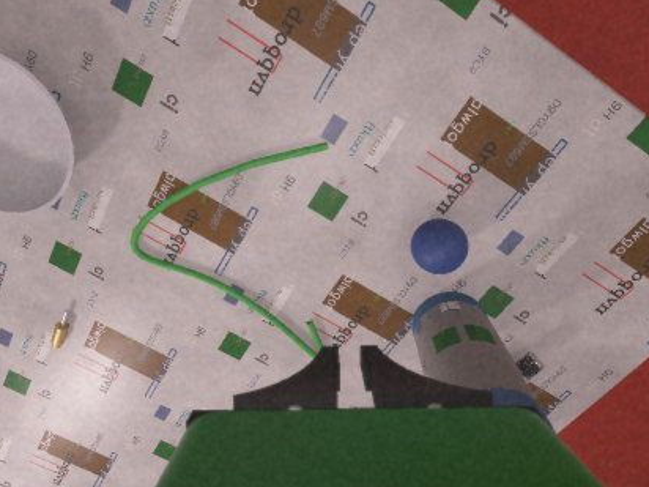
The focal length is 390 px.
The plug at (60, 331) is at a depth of 33.9 centimetres.
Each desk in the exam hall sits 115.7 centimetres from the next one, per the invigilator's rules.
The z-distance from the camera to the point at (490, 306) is 31.8 centimetres.
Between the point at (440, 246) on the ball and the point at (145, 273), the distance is 23.5 centimetres.
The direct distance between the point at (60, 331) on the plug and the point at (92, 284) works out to 5.3 centimetres.
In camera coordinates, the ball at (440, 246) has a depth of 25.9 centimetres.
